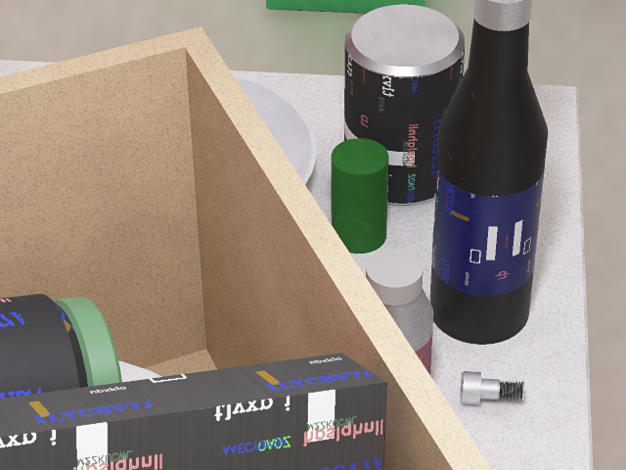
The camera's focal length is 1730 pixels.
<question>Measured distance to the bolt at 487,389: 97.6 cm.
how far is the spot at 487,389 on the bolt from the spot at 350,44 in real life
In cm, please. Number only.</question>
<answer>23.3</answer>
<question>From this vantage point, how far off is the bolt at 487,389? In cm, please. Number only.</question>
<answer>97.6</answer>
